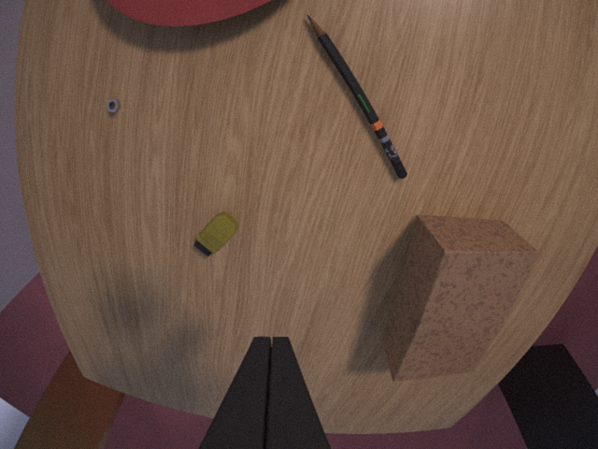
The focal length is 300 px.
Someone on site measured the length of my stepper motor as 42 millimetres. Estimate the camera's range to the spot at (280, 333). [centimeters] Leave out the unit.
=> 27.8
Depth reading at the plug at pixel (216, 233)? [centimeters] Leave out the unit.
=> 21.6
